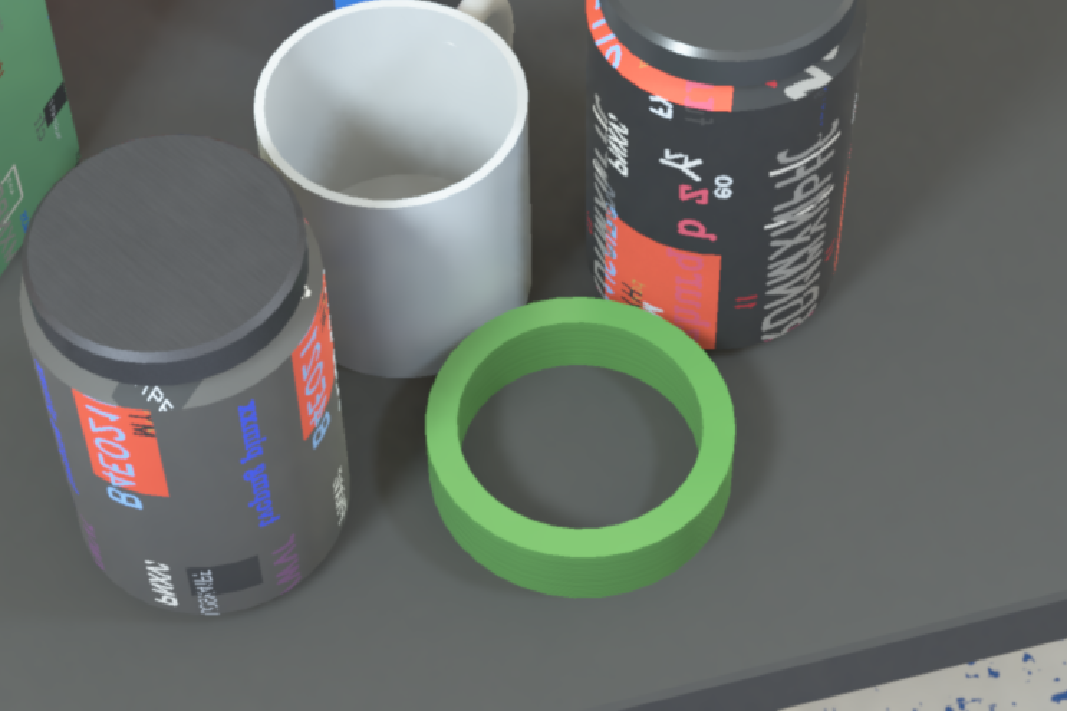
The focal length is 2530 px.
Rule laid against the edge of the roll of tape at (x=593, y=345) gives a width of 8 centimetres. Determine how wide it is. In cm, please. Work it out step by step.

True span ≈ 8.0 cm (your figure)
There's nothing to calculate: the width is 8.0 cm.
